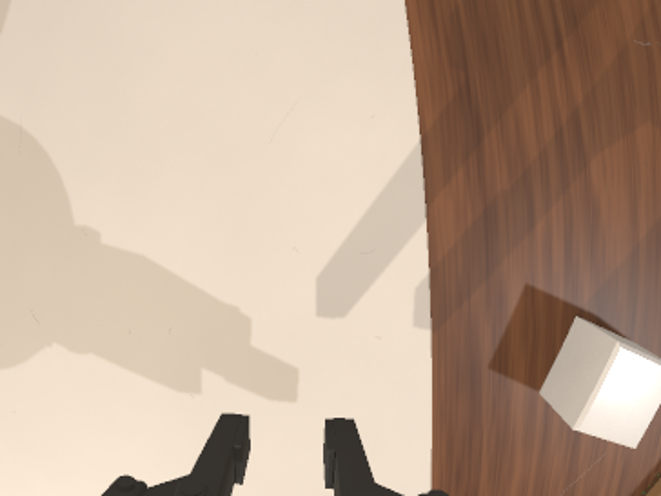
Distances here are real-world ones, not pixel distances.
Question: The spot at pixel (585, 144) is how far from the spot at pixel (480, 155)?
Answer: approximately 0.039 metres

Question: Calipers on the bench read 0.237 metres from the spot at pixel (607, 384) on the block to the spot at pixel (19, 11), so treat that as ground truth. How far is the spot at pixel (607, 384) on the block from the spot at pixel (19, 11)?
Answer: 0.237 metres

